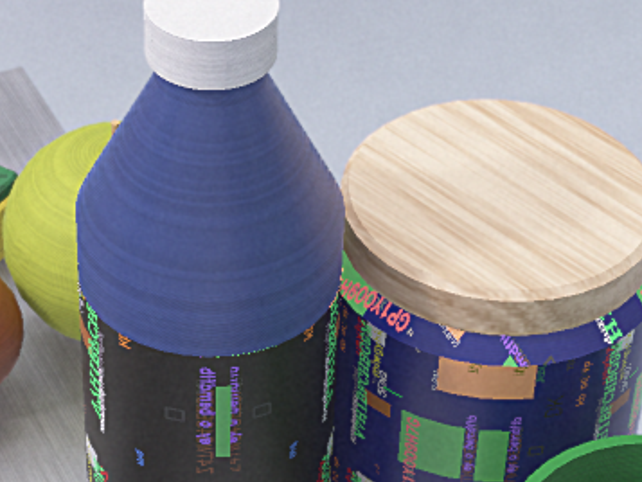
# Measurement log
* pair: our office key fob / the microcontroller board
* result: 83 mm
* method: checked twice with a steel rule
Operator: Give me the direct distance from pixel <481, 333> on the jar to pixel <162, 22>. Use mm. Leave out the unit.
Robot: 116
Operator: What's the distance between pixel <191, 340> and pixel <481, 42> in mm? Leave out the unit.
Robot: 1695
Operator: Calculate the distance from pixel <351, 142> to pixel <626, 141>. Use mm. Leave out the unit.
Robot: 254
